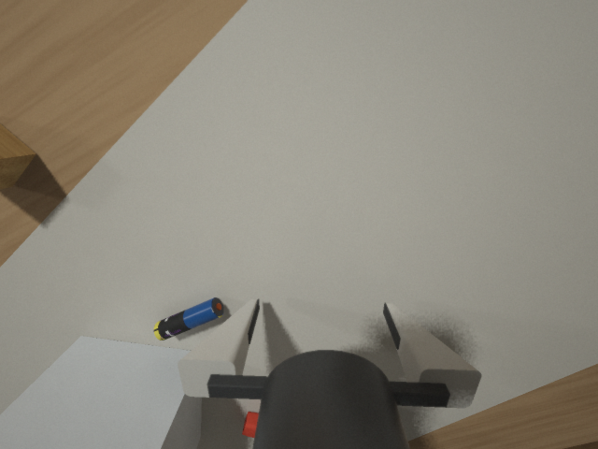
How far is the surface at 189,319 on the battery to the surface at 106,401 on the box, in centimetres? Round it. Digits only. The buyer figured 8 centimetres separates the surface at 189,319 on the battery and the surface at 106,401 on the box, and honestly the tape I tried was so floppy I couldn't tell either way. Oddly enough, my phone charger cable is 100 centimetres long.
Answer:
7
